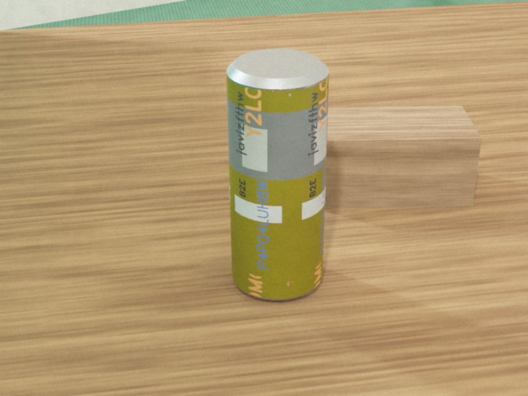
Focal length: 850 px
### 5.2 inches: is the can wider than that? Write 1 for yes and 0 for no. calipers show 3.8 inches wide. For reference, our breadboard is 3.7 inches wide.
0

